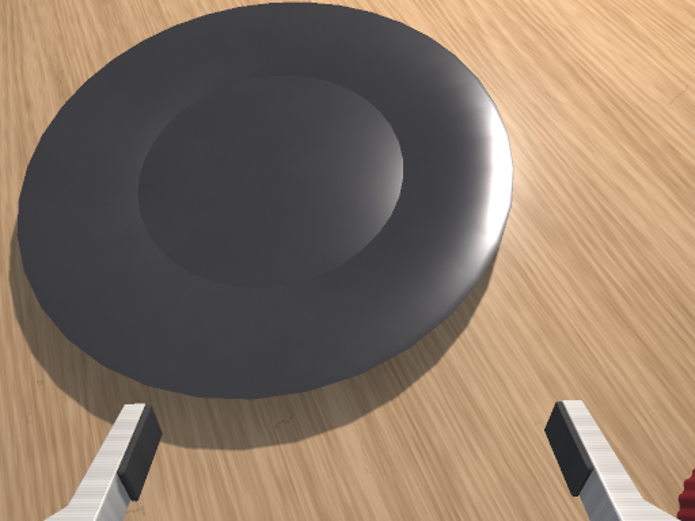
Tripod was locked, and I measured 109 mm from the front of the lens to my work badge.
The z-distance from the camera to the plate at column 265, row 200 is 210 mm.
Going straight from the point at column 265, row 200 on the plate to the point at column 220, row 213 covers 21 mm.
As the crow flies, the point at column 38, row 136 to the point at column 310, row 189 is 154 mm.
